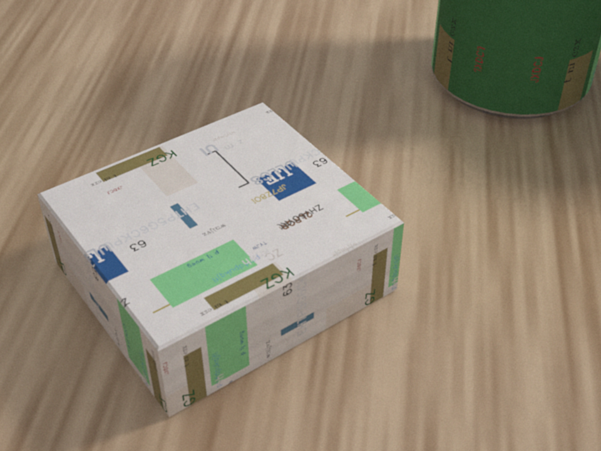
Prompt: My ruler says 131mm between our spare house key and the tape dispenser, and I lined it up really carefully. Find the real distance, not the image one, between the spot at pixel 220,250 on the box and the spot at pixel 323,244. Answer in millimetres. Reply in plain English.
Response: Straight line: 30mm.

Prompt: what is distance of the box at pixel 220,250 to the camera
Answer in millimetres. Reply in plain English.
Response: Looks like 255mm.

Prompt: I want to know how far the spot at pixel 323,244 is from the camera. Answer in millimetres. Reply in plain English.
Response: Close to 257mm.

